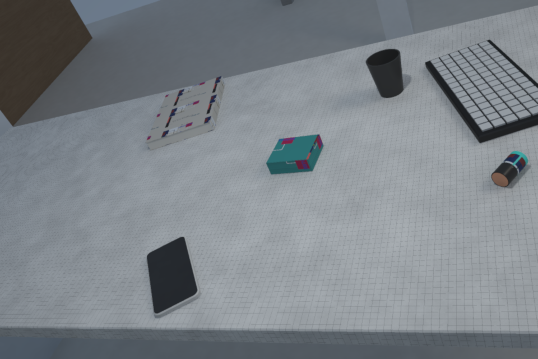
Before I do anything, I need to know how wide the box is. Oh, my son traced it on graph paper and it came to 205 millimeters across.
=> The box has a width of 205 millimeters.
